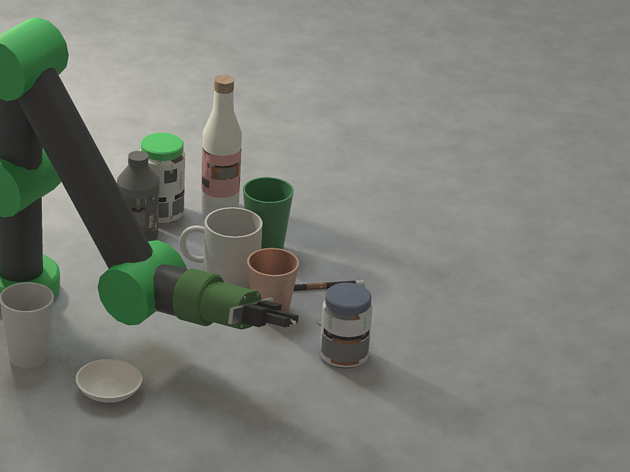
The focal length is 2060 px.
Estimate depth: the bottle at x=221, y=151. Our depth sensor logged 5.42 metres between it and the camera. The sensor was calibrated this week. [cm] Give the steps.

Distance from the camera ≈ 542.0 cm (as stated)
So the depth is 542.0 cm.
